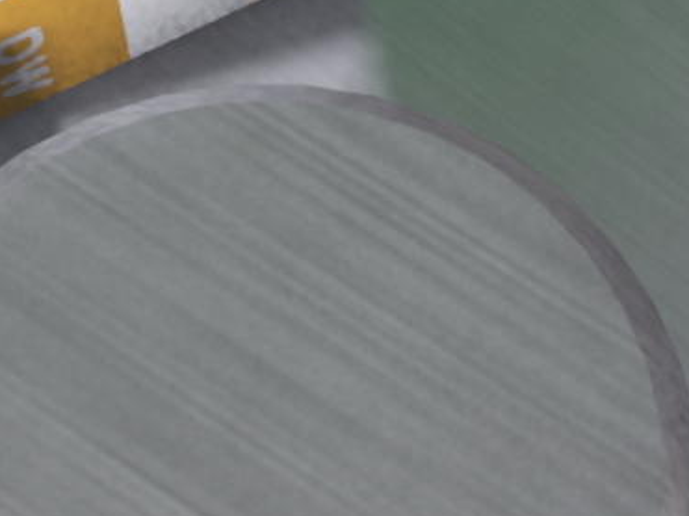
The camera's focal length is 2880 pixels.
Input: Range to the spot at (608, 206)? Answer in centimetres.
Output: Approx. 32.2 centimetres
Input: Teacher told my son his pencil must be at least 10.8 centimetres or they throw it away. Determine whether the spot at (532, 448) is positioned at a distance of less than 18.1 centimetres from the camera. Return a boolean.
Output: False
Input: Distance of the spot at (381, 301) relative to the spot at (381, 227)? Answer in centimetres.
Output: Approx. 0.8 centimetres
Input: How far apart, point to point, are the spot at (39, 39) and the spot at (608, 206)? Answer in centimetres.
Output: Approx. 6.5 centimetres
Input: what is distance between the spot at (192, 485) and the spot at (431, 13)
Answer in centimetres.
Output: Approx. 8.1 centimetres
